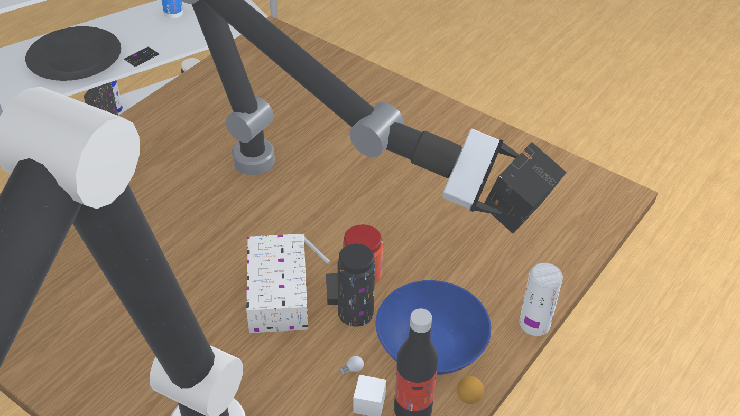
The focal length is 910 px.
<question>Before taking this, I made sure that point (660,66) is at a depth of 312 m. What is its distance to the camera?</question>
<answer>I think there's been a mix-up: it looks like 312 cm, not 312 m.</answer>
